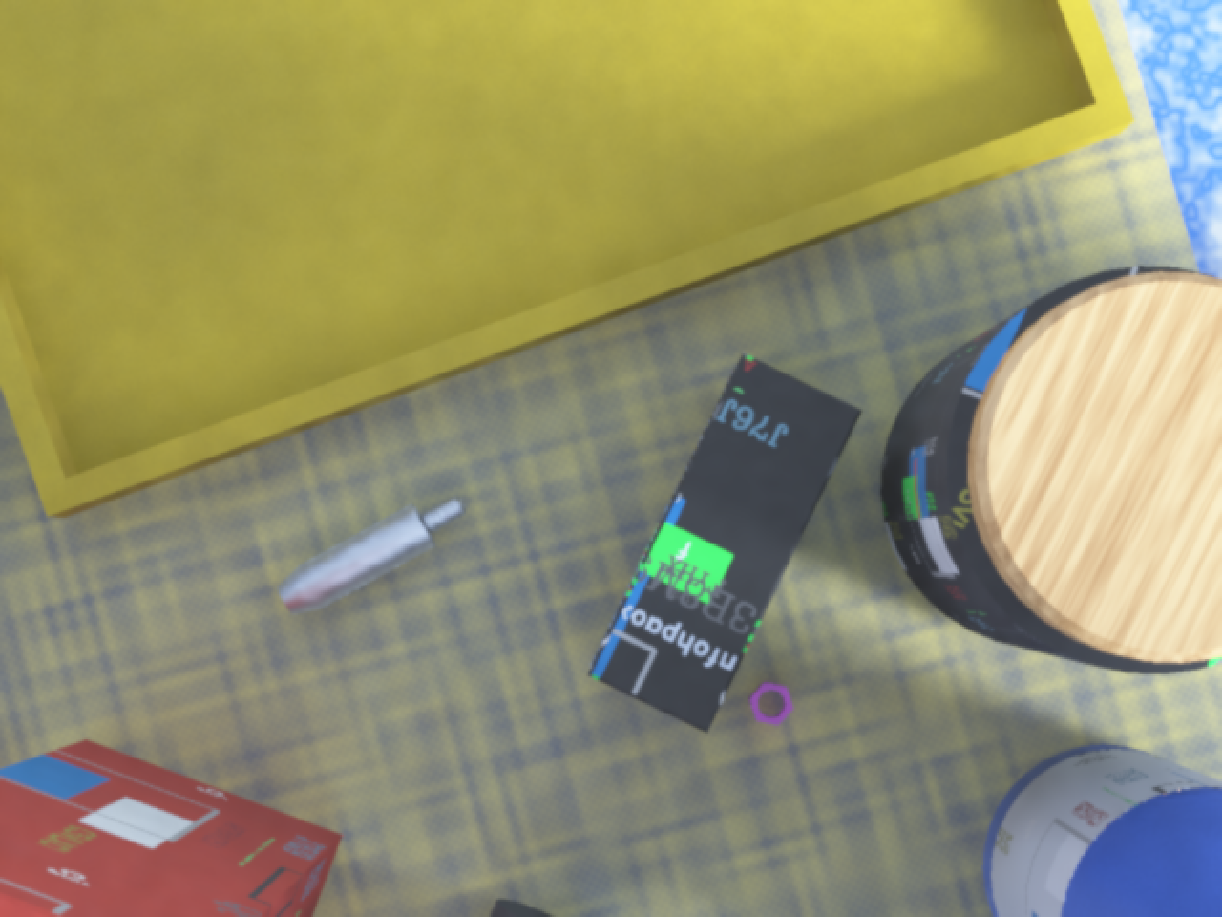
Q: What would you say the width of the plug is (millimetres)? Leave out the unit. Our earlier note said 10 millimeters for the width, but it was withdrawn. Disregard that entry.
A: 12
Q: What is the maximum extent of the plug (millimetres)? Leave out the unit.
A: 50
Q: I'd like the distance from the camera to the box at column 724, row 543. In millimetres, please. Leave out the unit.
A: 534
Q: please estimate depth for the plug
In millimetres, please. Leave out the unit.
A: 599
